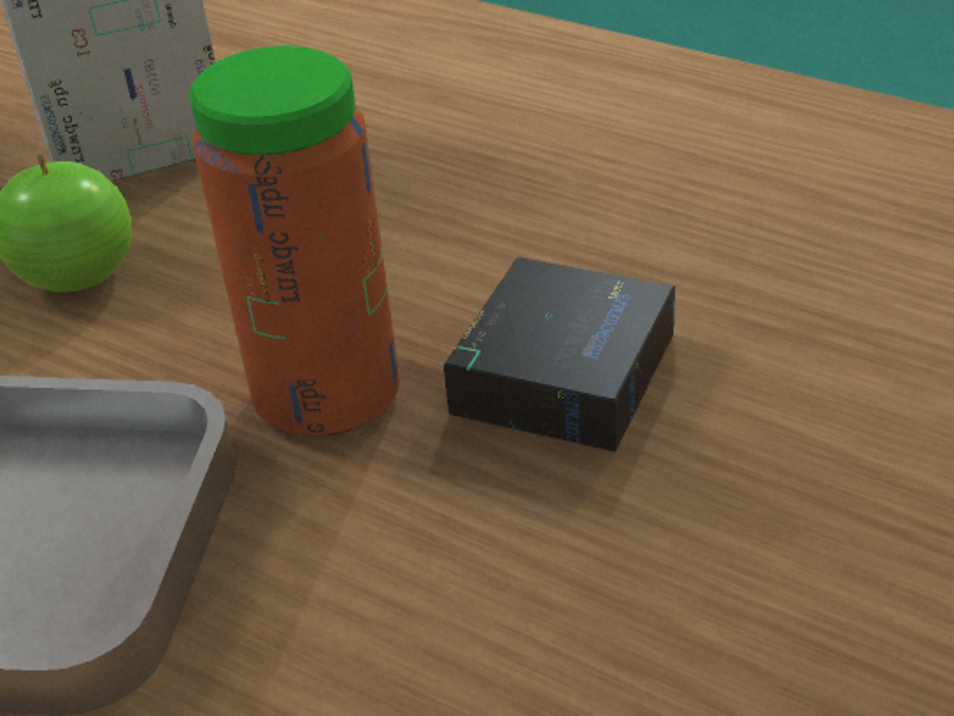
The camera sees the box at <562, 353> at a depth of 554 millimeters.
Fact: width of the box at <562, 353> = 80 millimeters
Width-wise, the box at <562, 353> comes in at 80 millimeters.
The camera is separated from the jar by 492 millimeters.
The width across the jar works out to 60 millimeters.
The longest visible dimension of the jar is 152 millimeters.
